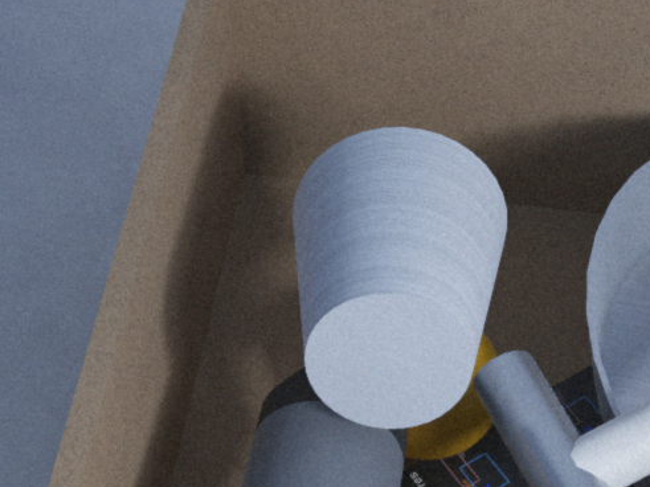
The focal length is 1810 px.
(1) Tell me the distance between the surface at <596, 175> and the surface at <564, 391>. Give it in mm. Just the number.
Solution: 126
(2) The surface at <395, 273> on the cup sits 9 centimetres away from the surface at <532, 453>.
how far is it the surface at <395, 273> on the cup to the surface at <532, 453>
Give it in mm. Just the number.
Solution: 90
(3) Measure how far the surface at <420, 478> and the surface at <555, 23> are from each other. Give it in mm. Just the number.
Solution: 220
